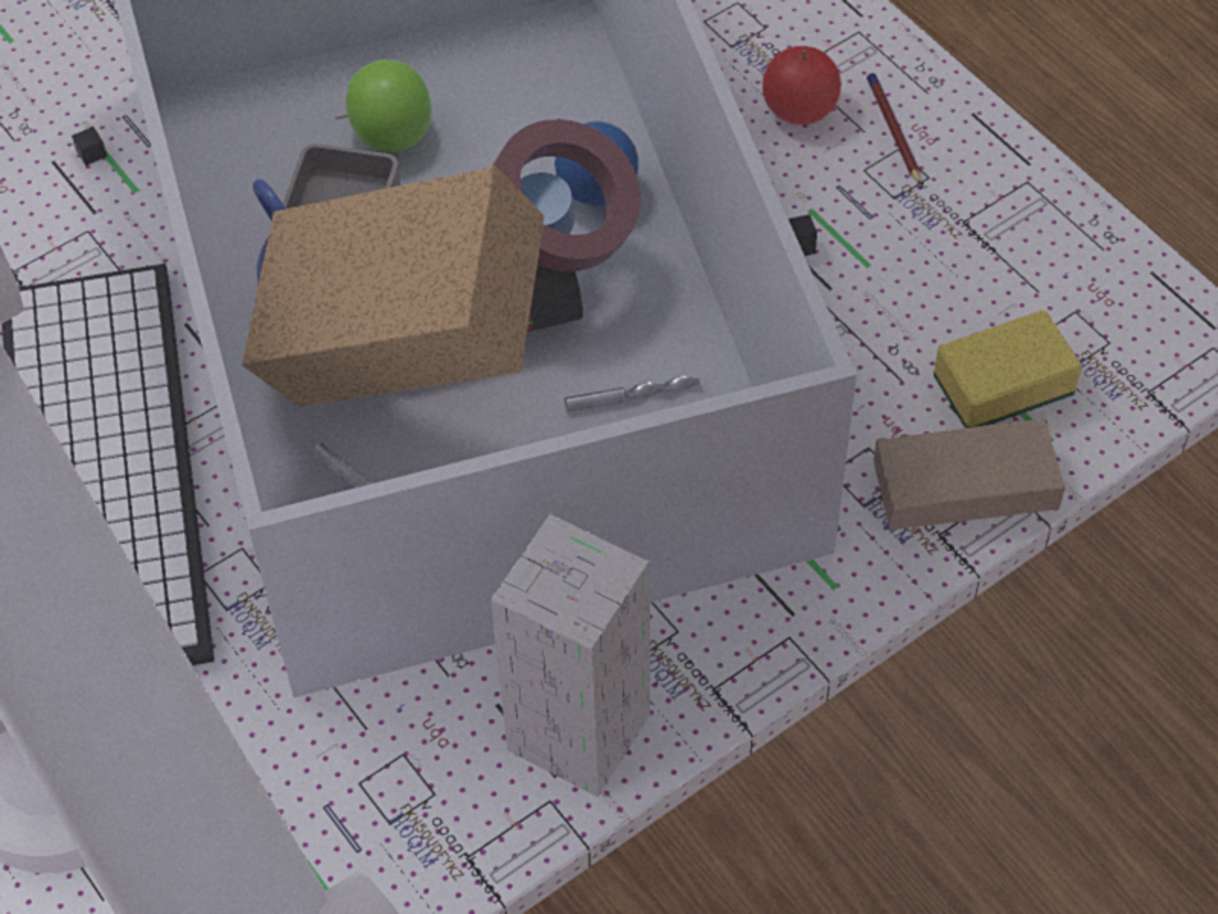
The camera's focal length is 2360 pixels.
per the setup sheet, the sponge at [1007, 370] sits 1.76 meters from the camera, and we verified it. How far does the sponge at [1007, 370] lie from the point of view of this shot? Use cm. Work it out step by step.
Depth = 176.0 cm (your figure)
Answer: 176.0 cm
